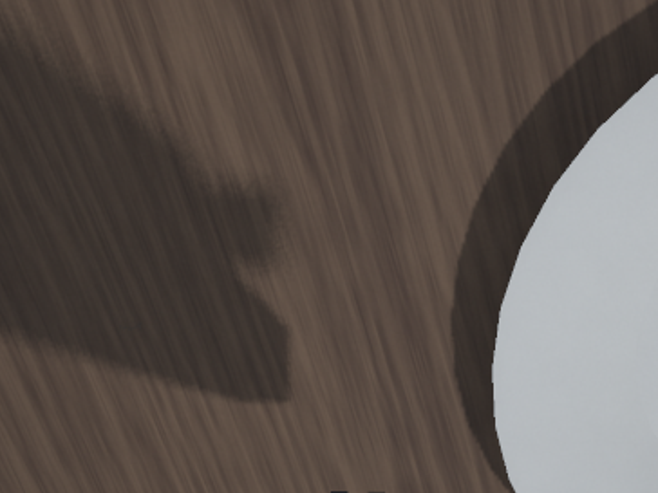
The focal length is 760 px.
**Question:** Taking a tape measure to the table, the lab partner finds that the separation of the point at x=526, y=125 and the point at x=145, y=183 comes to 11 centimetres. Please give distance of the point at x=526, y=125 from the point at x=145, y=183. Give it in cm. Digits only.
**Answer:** 11

